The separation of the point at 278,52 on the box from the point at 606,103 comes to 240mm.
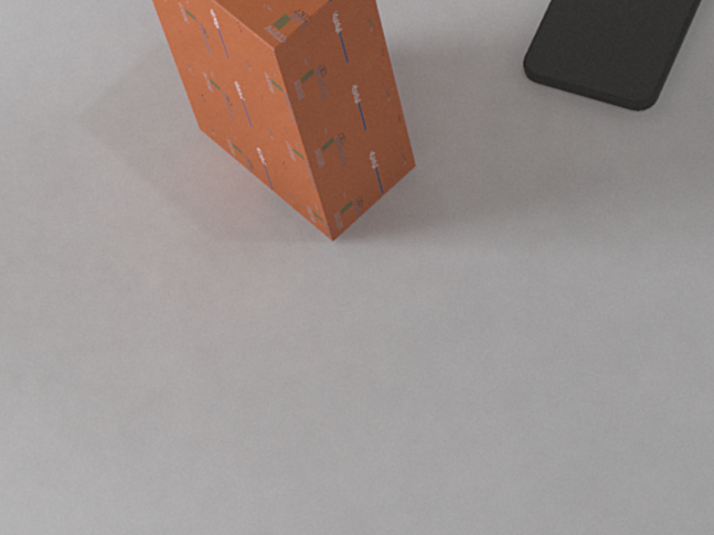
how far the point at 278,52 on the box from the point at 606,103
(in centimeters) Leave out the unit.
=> 24
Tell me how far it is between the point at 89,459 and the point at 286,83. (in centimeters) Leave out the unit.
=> 23
